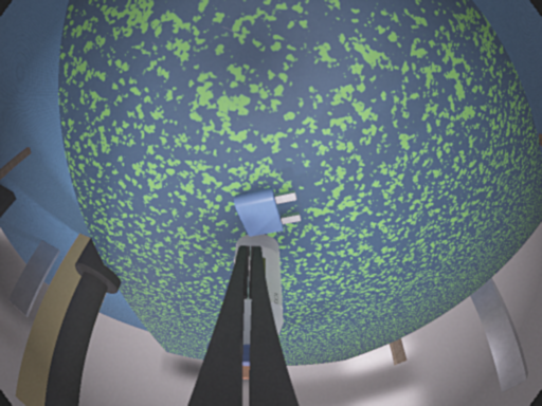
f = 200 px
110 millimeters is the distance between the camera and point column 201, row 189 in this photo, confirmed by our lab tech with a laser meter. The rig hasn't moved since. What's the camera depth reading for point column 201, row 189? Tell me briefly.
The depth of point column 201, row 189 is 110 millimeters.
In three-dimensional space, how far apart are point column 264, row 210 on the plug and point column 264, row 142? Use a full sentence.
The vector from point column 264, row 210 on the plug to point column 264, row 142 has a length of 36 millimeters.
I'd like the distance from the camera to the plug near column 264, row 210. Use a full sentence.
In camera coordinates, the plug near column 264, row 210 has a depth of 108 millimeters.
